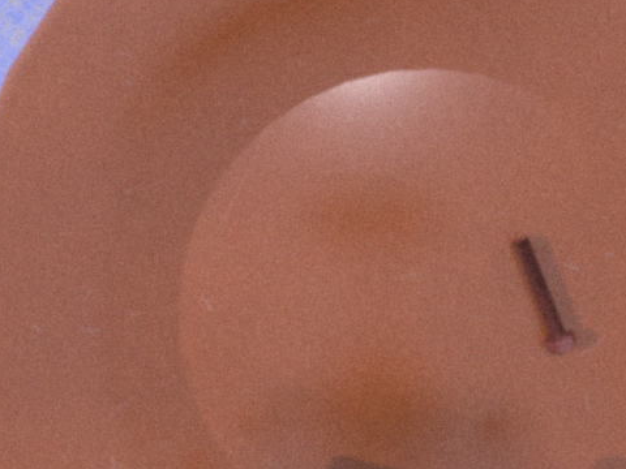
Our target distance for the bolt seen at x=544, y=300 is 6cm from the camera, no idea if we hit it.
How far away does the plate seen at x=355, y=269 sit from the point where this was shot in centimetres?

About 13cm.

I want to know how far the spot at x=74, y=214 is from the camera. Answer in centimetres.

About 13cm.

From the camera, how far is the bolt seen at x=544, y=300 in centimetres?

About 12cm.

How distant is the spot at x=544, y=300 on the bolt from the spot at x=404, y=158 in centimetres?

About 5cm.

